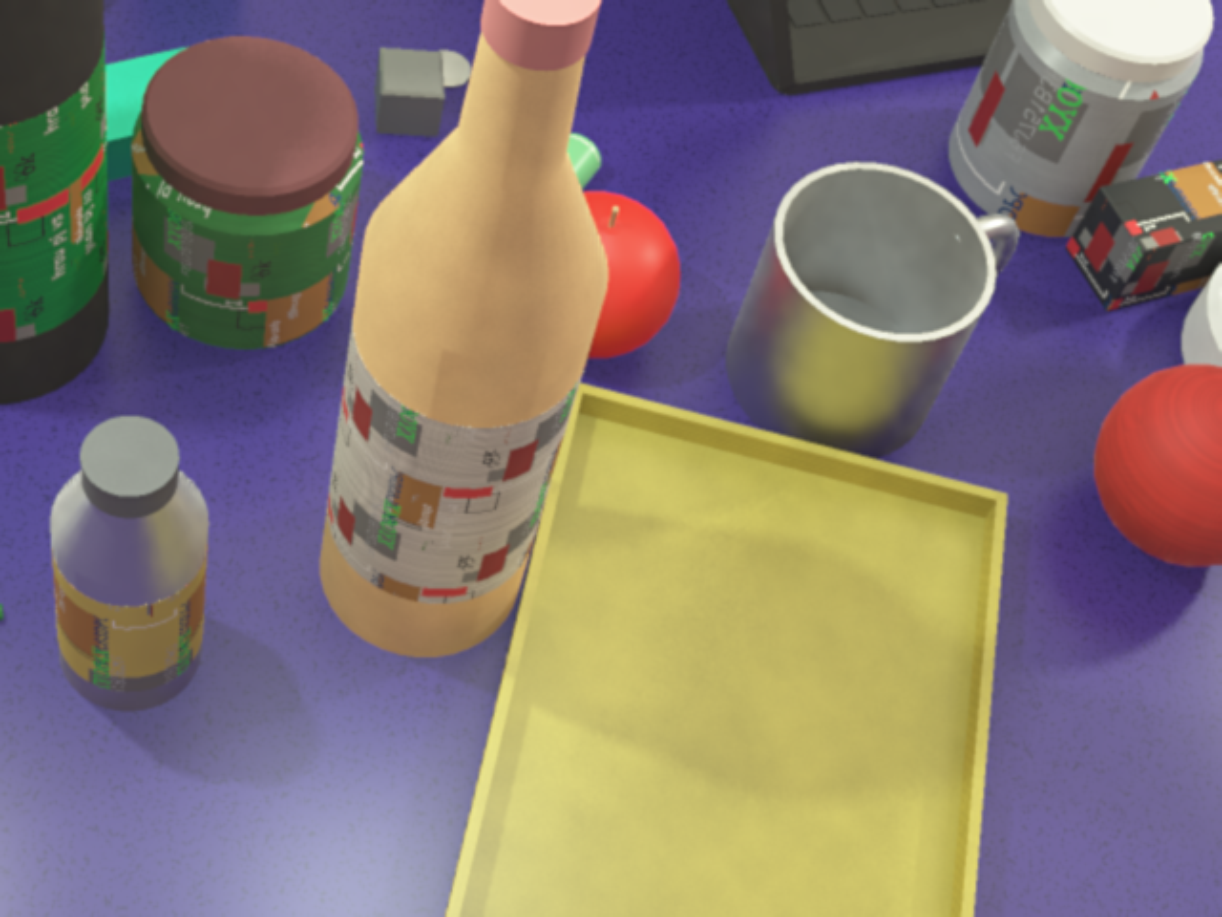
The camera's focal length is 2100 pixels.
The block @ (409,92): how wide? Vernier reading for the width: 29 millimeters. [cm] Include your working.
Actual size = 2.9 cm (your figure)
Answer: 2.9 cm
